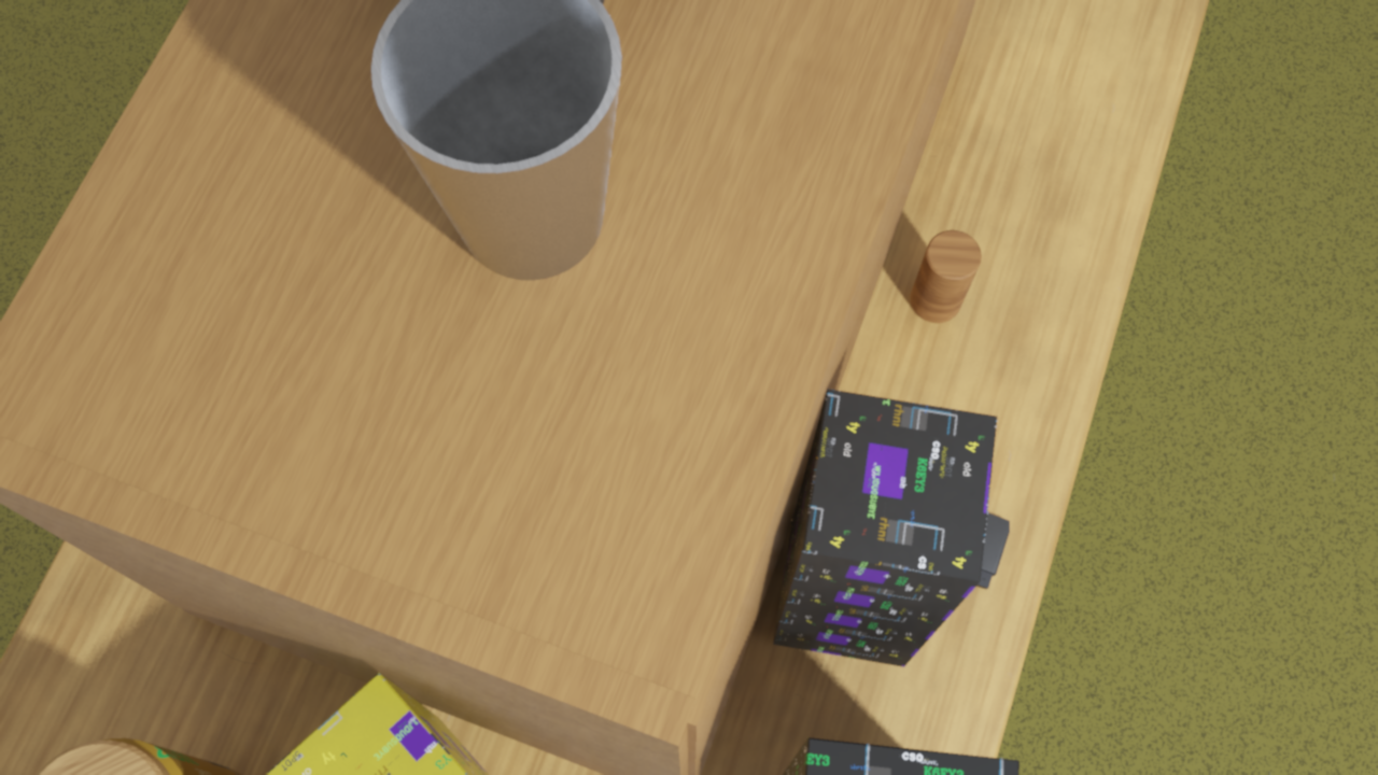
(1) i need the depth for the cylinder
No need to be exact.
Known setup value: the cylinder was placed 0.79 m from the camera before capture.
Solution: 0.79 m
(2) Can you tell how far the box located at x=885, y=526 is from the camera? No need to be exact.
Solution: 0.58 m
